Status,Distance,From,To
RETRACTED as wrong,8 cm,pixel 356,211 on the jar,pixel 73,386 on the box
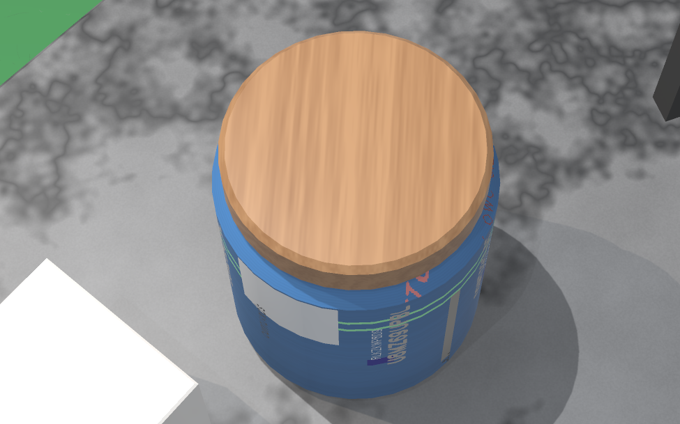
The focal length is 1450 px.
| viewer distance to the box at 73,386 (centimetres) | 42 |
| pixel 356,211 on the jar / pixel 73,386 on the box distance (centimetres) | 10 |
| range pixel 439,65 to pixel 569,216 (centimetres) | 12 |
